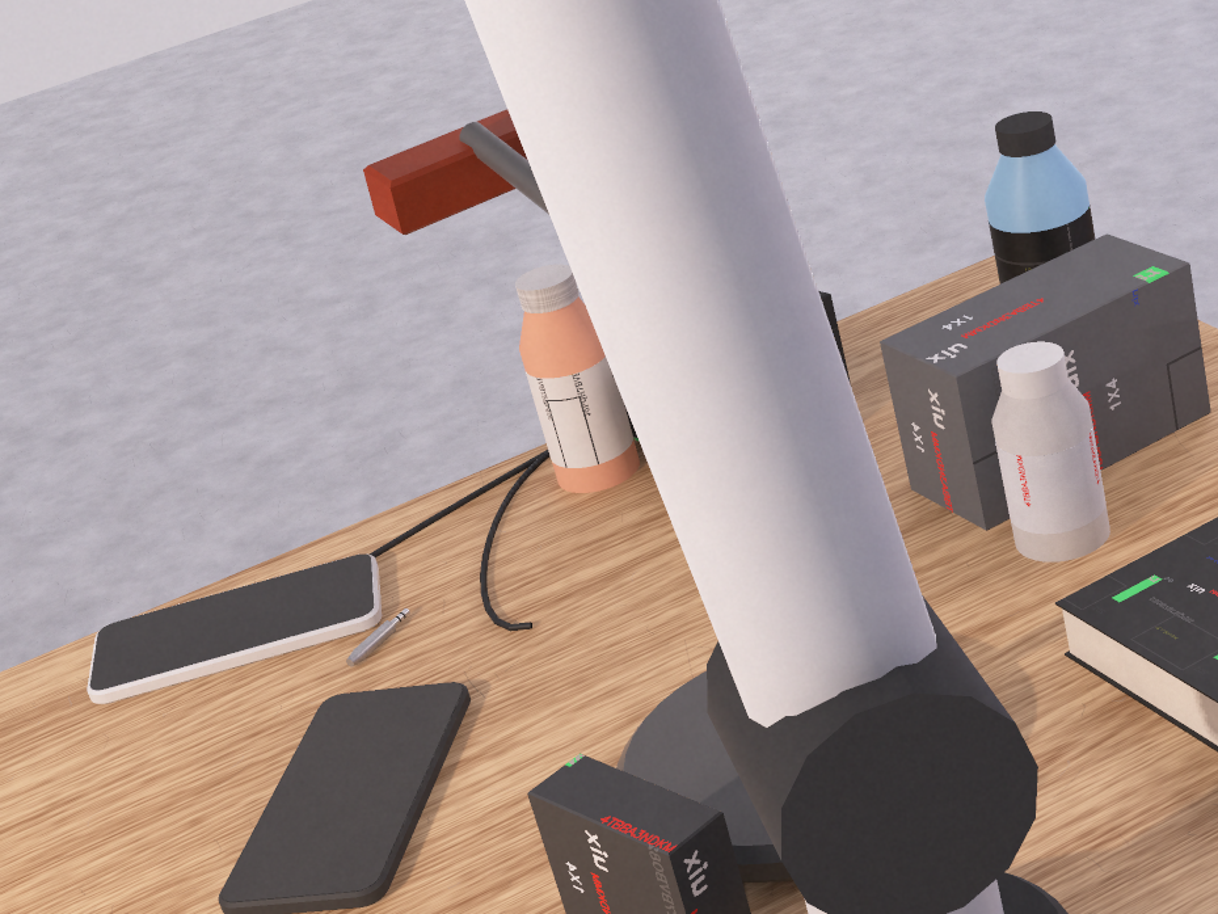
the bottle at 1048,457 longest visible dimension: 0.1 meters
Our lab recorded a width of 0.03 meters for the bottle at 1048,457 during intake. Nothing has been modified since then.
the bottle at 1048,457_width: 0.03 meters
